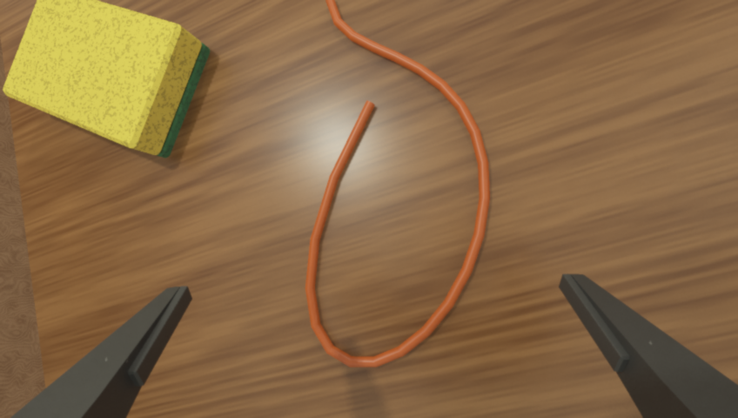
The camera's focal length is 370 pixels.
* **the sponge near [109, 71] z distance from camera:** 190mm.
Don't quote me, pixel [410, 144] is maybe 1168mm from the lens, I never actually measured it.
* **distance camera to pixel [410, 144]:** 174mm.
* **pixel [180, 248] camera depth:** 199mm.
